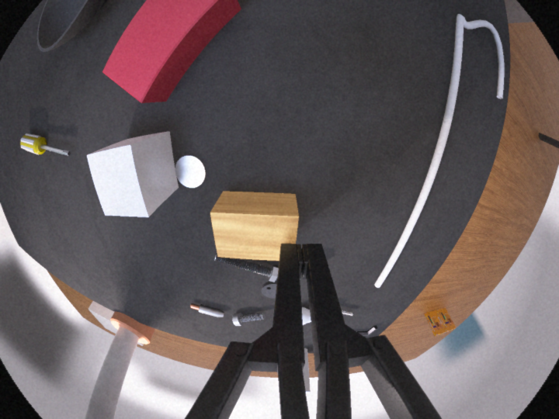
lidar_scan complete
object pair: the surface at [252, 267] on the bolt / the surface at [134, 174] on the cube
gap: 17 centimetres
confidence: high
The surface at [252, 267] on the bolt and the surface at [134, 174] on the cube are 17 centimetres apart.
